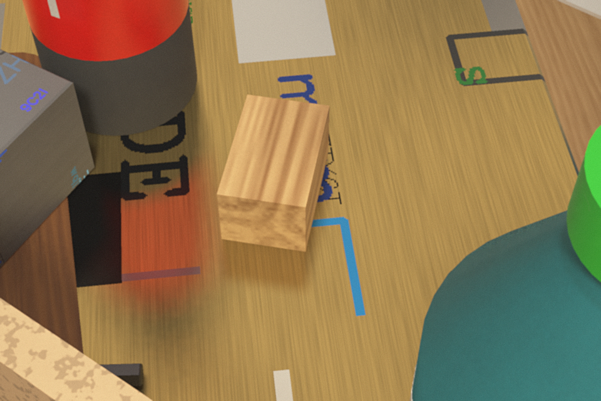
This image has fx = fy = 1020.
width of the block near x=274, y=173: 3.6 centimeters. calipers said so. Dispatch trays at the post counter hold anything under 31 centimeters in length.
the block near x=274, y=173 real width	3.6 centimeters
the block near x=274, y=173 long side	5.4 centimeters
